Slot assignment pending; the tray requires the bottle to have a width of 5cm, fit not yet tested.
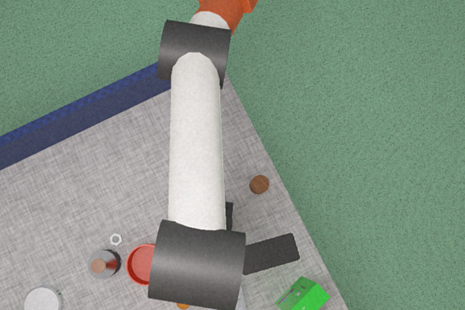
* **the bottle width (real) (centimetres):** 6
